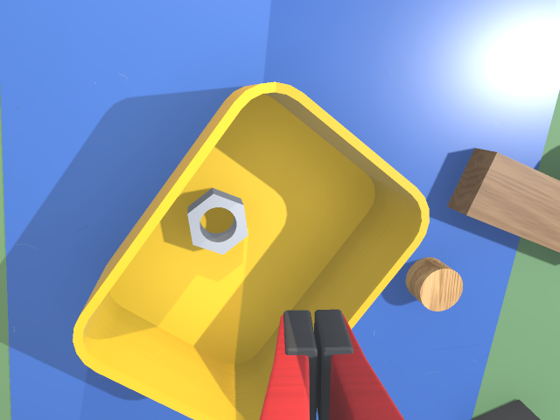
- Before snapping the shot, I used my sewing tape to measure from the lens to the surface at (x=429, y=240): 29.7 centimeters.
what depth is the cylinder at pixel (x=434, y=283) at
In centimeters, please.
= 28.2
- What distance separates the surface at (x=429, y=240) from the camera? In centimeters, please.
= 29.7
